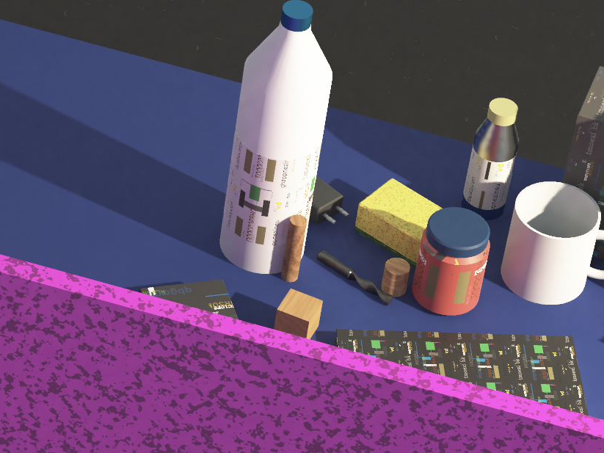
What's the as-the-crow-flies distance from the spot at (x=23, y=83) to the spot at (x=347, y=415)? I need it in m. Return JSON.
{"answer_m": 1.01}
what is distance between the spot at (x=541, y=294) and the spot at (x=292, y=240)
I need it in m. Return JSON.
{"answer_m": 0.27}
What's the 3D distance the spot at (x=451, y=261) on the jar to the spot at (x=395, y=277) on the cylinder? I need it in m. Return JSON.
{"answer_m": 0.07}
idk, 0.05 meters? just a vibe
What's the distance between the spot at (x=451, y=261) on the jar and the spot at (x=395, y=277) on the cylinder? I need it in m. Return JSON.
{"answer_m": 0.07}
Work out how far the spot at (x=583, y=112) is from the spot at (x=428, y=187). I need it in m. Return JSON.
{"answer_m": 0.23}
